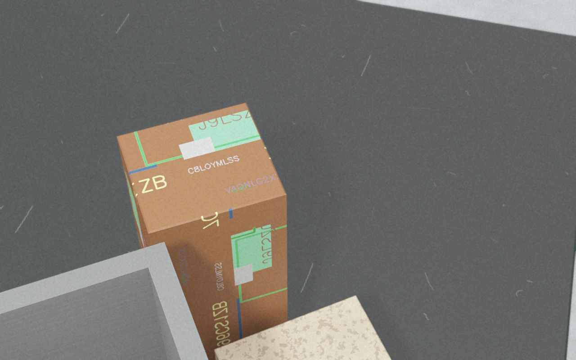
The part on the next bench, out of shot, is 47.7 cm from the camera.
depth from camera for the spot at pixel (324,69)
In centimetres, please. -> 83.6 cm.
